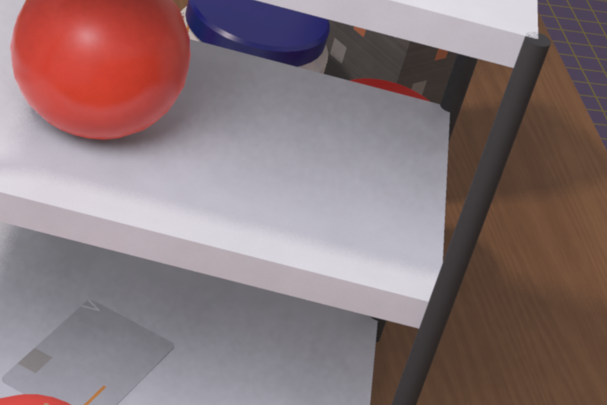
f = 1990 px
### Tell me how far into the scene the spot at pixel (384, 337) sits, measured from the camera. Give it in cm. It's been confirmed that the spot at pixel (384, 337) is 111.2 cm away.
111.2 cm

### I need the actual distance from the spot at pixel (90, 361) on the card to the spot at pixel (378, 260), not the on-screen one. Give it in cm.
about 18.8 cm

